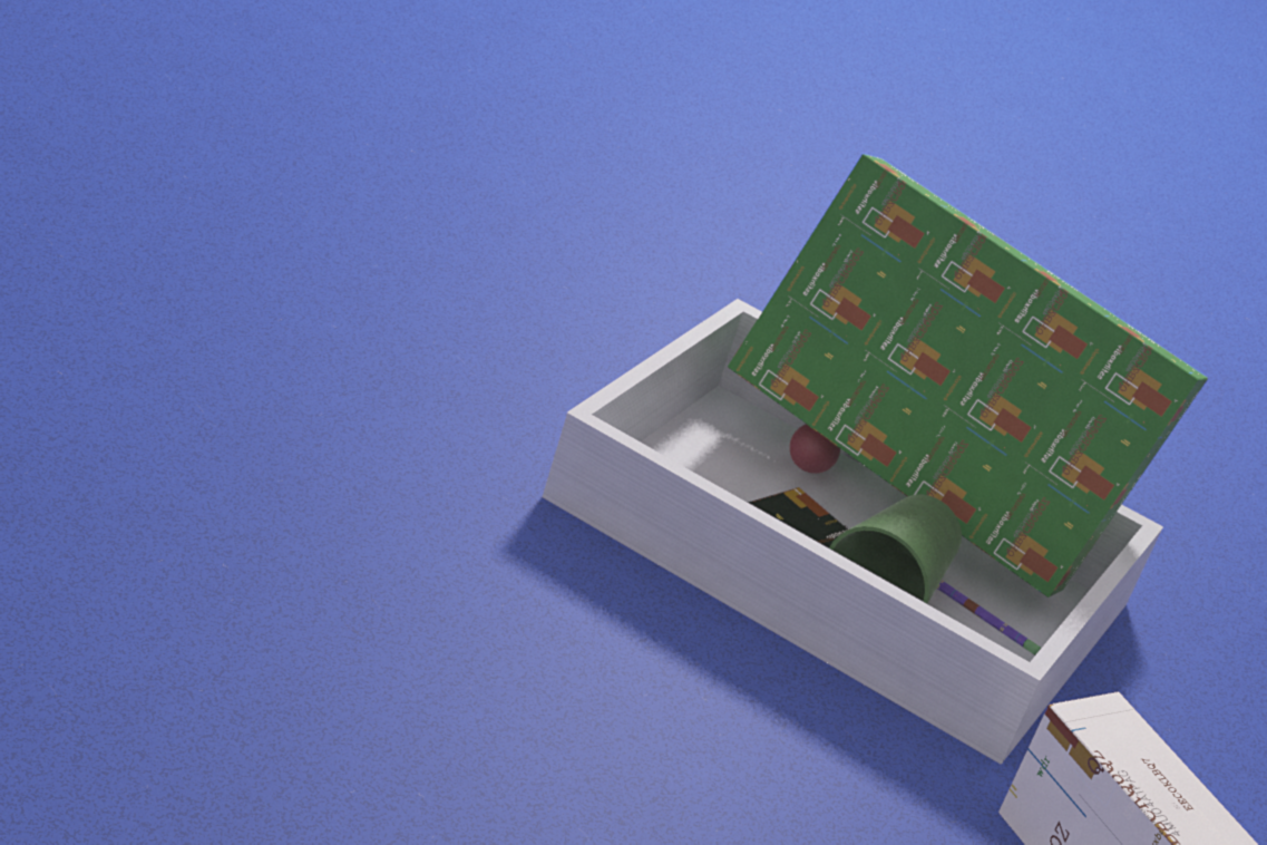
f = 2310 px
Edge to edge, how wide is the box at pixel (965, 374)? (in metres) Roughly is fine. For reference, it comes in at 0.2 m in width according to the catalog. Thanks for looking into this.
0.2 m
